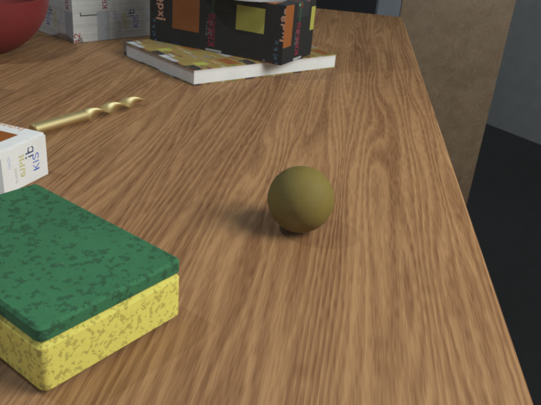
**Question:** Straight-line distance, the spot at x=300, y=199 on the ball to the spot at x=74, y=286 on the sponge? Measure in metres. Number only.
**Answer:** 0.116

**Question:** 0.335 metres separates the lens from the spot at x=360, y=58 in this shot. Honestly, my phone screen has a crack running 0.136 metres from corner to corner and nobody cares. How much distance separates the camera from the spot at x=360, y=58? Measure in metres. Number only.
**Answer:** 0.335

